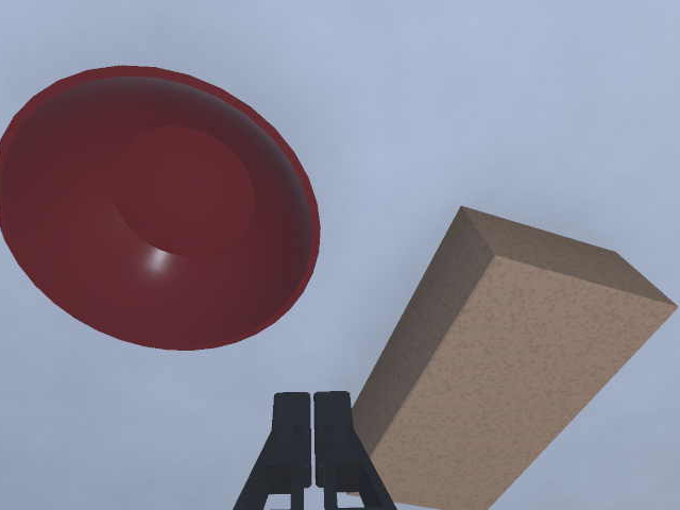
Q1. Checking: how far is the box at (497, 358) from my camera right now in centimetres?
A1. 19.3 cm

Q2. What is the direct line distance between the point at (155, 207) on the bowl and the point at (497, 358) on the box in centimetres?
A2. 16 cm

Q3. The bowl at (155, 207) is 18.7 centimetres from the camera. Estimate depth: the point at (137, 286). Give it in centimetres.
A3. 19.2 cm

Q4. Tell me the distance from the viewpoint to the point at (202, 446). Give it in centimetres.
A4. 28 cm

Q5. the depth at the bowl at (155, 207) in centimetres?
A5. 18.7 cm

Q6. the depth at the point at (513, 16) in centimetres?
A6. 16.3 cm

